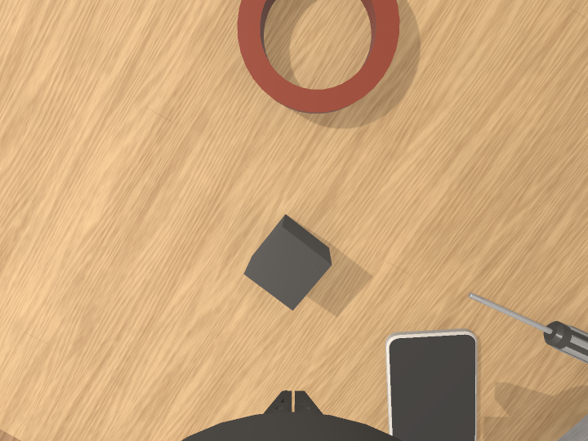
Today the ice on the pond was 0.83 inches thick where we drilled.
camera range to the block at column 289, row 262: 11 inches.
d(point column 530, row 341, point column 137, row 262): 13 inches.
